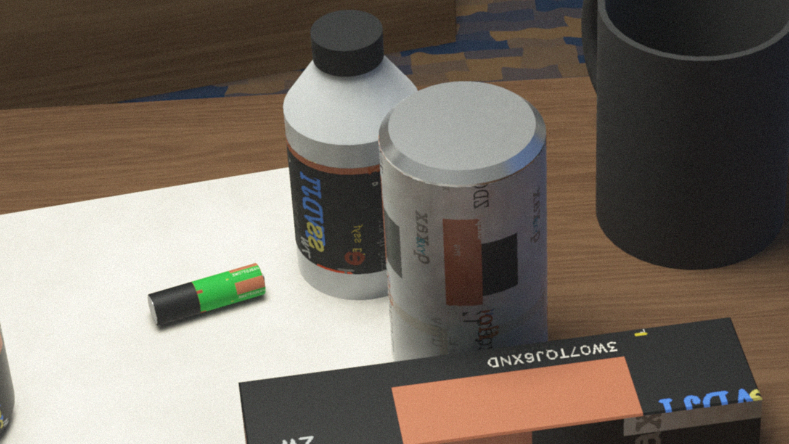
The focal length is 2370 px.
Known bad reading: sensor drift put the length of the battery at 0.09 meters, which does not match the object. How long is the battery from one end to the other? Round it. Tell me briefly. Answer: About 0.05 meters, I think.
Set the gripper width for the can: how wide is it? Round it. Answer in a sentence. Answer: That'd be about 0.07 meters.
